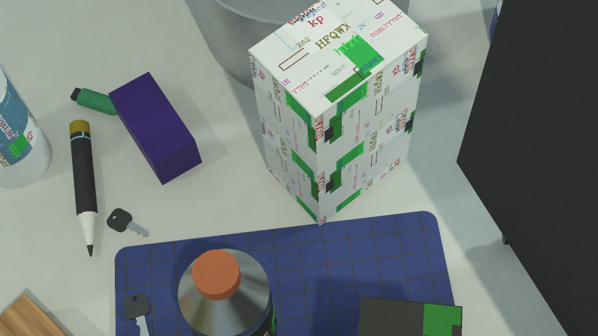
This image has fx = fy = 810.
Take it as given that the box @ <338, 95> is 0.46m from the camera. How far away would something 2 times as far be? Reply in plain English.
Going by the figure you gave, it's 0.92m.

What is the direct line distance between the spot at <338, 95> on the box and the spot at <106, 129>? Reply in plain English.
Taking depth into account, the spot at <338, 95> on the box and the spot at <106, 129> are 0.255m apart.

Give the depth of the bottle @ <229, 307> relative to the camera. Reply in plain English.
The bottle @ <229, 307> sits 0.467m from the camera.

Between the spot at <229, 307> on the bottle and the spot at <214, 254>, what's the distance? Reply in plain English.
The vector from the spot at <229, 307> on the bottle to the spot at <214, 254> has a length of 0.033m.

